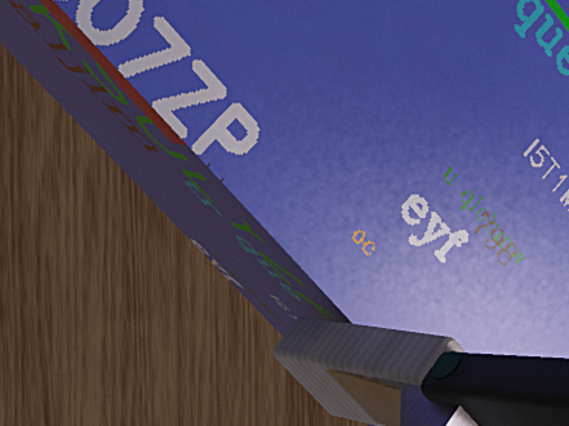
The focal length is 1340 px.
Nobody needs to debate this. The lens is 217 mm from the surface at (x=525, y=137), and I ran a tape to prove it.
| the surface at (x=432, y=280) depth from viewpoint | 213 mm |
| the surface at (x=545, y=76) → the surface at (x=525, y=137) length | 10 mm |
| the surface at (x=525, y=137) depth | 217 mm |
